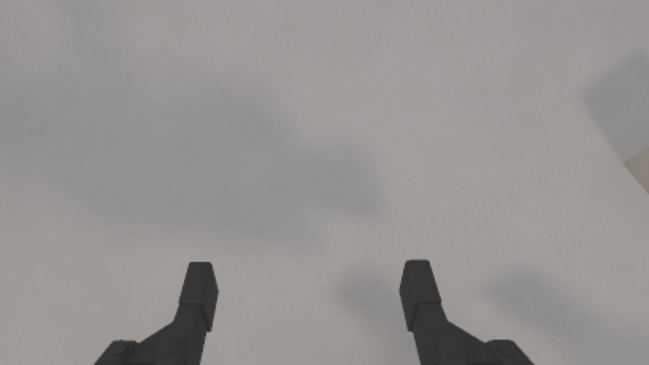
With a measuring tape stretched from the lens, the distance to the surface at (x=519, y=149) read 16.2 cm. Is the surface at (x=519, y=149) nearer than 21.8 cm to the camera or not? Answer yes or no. Yes.
